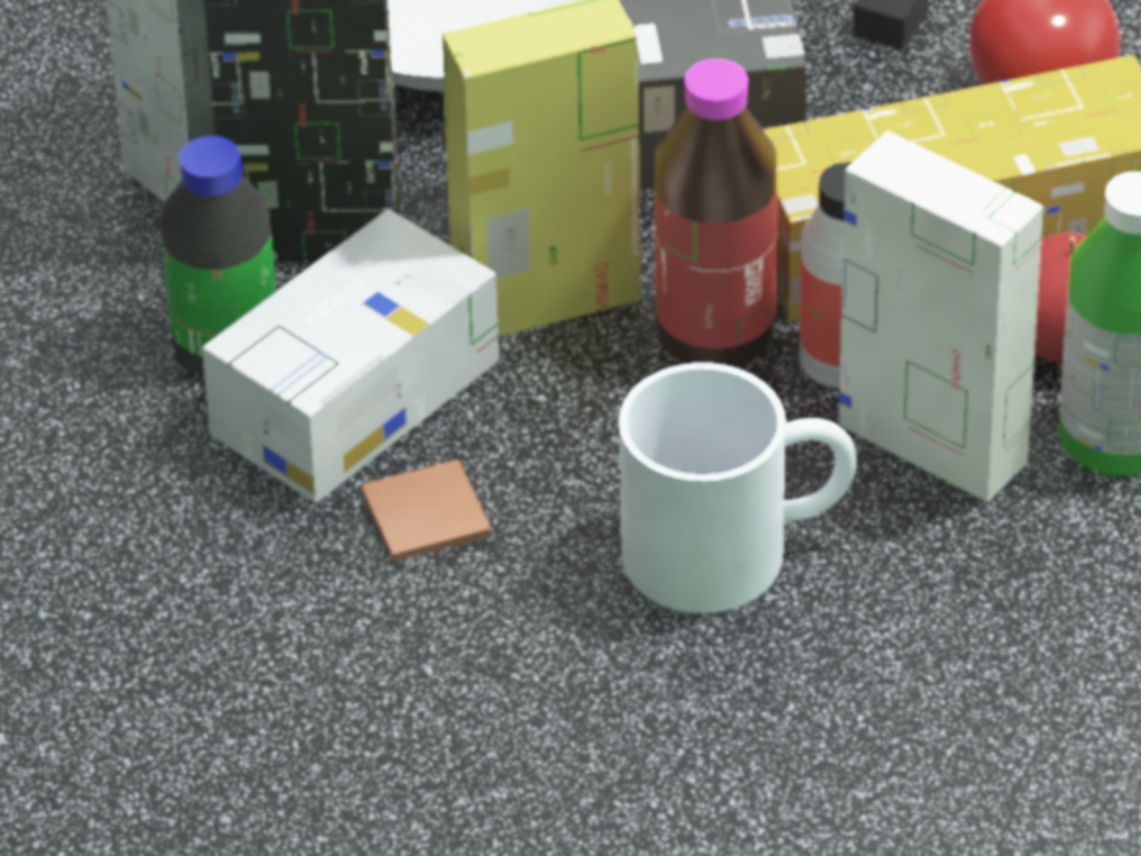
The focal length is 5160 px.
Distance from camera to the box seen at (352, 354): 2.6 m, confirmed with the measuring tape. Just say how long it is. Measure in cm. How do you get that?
Depth = 260.0 cm (given)
Edge pixels: (231, 447), (471, 260)
Size in the image = sqrt((471 - 231)**2 + (447 - 260)**2) = 304 px
Real size = depth * size in the image / focal length = 260.0 * 304 / 5160 = 15.3 cm
